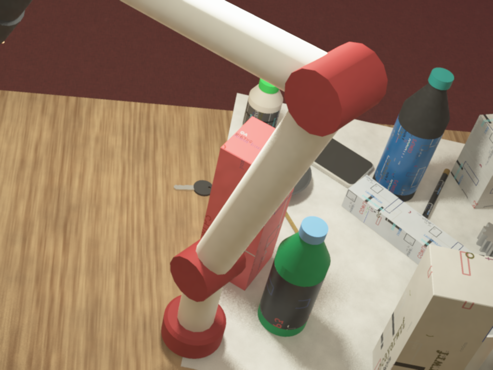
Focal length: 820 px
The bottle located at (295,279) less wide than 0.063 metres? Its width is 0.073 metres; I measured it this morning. No.
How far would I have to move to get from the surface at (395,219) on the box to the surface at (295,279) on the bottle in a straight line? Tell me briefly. Straight line: 0.311 metres.
